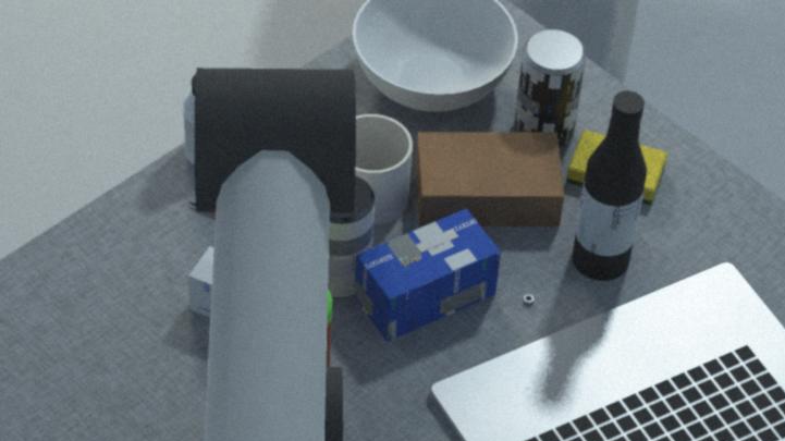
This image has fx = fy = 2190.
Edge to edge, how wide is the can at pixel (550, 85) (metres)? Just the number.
0.06
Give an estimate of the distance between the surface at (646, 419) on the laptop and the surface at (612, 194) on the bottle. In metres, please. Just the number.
0.22
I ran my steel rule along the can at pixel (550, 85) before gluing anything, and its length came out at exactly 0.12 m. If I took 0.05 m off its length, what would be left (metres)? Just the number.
0.07
